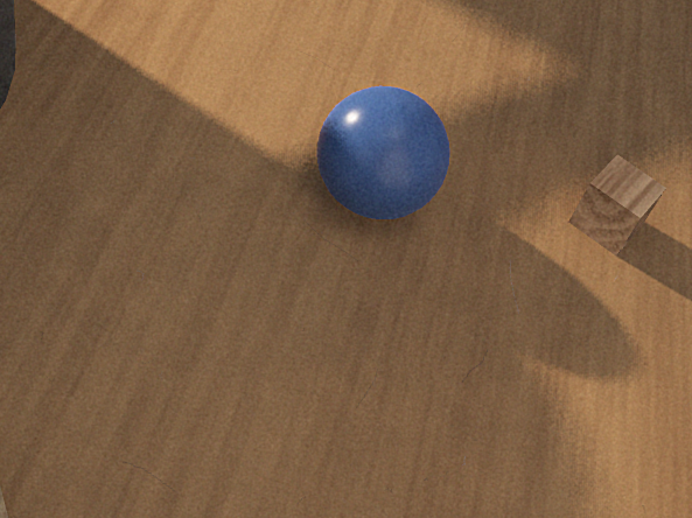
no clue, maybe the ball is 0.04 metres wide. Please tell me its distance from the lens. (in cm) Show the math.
Actual size ≈ 4.1 cm
Edge pixels: (316, 152), (448, 152)
Size in the image = 448 − 316 = 132 px
Focal length ≈ 990 px
Depth = focal length × actual size ÷ size in the image = 990 × 4.1 ÷ 132 = 30.7 cm
